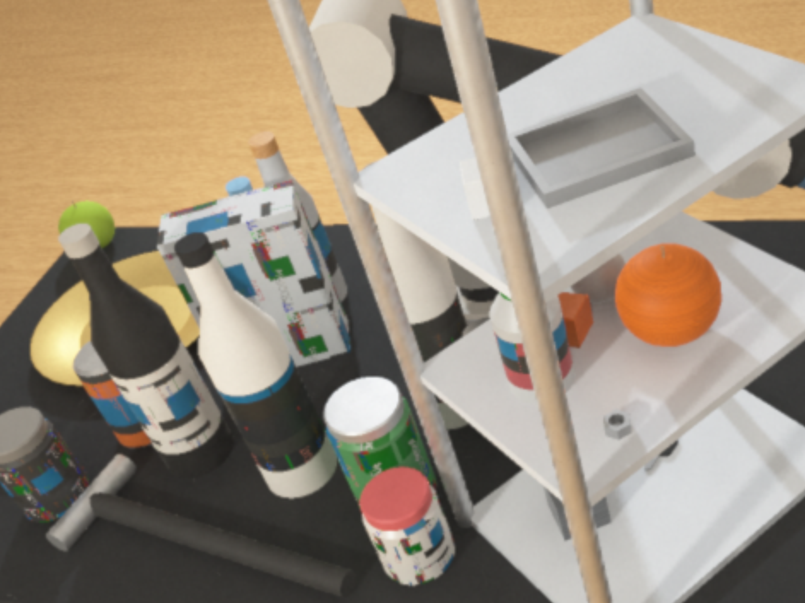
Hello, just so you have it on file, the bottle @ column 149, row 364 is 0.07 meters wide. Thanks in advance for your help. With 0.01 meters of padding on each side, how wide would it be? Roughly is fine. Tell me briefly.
Going by the figure you gave, it's 0.09 meters.
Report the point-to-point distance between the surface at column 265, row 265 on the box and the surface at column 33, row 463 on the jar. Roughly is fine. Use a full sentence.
Taking depth into account, the surface at column 265, row 265 on the box and the surface at column 33, row 463 on the jar are 0.29 meters apart.
